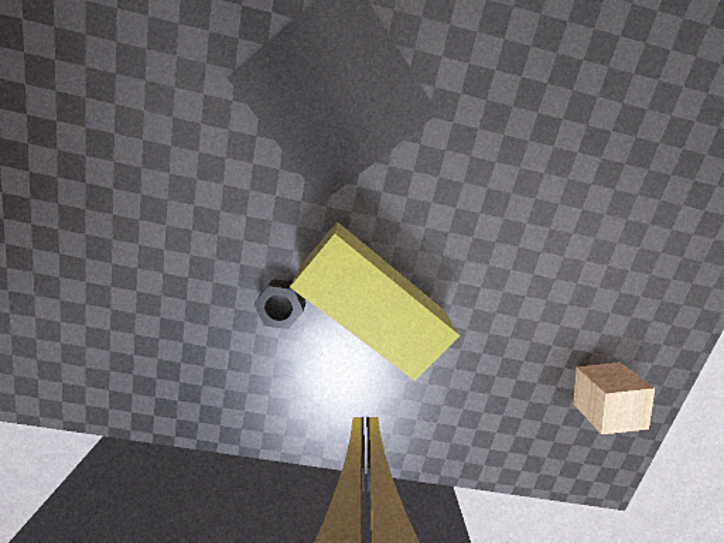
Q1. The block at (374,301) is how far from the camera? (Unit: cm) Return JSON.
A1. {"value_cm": 24.2}

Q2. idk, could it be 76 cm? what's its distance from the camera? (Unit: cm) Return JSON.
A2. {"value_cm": 24.2}

